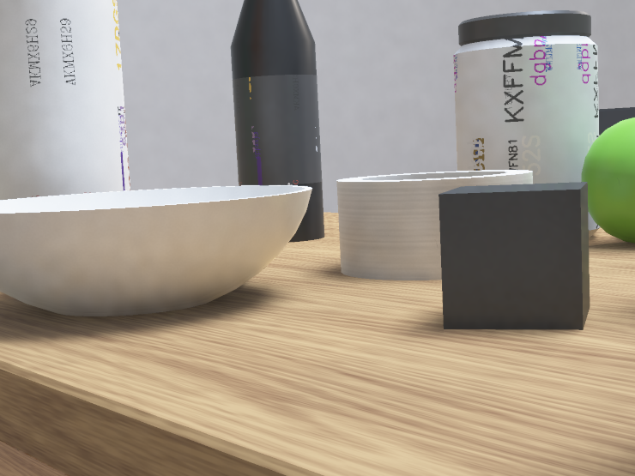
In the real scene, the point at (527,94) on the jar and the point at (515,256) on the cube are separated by 11 inches, point to point.
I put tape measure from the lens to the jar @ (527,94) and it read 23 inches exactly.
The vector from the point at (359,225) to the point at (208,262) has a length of 4 inches.
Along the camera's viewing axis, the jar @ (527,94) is 23 inches out.
